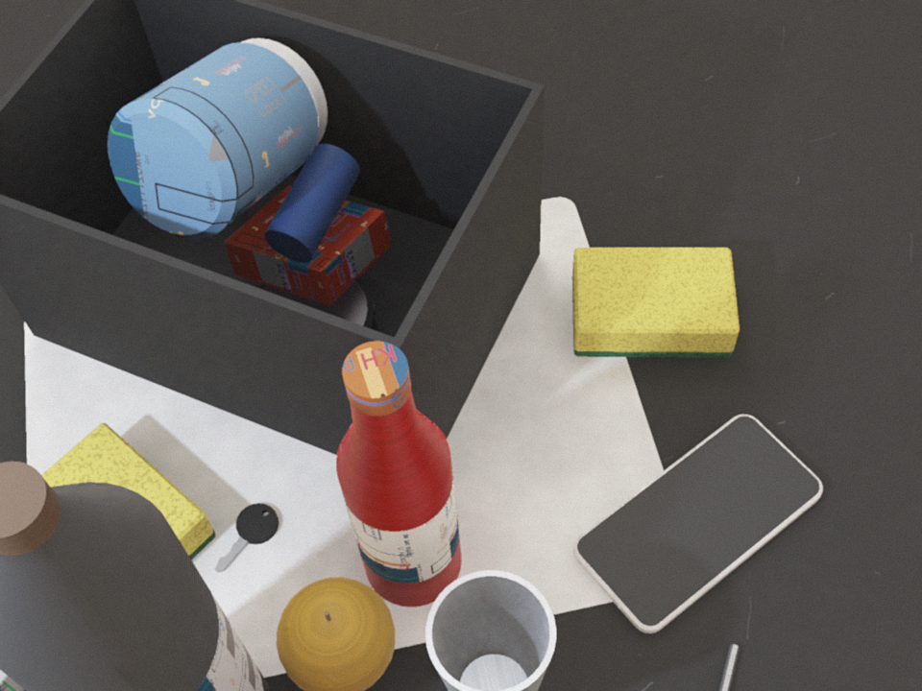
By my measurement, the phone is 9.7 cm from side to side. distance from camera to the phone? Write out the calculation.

True size: about 9.7 cm (your figure)
Opposite edges: (660, 474), (736, 566)
Size in pixels = sqrt((736 - 660)^2 + (566 - 474)^2) = 119 px
Focal length: about 1200 px
Distance = focal length * true size / size in pixels = 1200 * 9.7 / 119 = 97.8 cm
